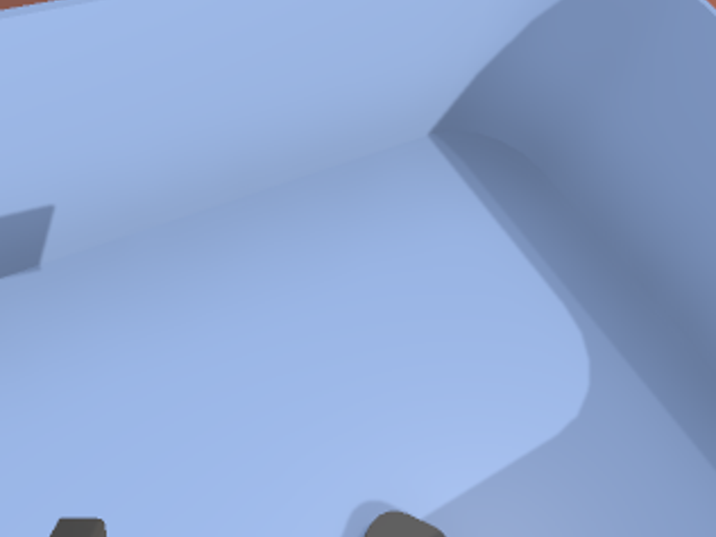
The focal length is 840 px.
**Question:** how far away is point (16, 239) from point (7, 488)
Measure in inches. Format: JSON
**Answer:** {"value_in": 2.2}

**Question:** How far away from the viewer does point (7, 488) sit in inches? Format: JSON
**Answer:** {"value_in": 7}

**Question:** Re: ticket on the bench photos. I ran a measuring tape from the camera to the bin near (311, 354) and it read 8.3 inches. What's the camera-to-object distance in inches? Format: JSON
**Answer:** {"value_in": 8.3}

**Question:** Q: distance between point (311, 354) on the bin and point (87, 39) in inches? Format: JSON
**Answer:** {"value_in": 3.6}

